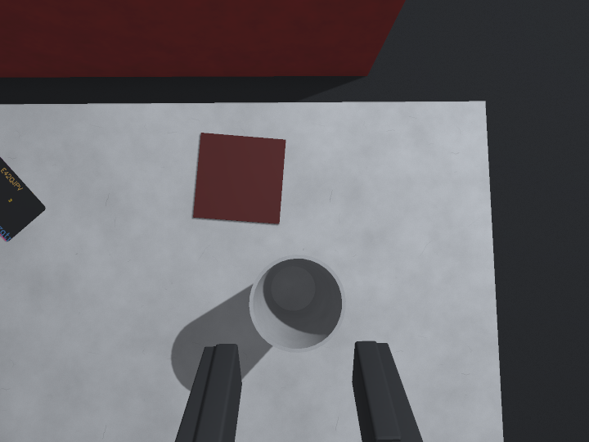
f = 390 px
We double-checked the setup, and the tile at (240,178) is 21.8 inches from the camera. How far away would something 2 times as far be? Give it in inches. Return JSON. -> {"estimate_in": 43.6}
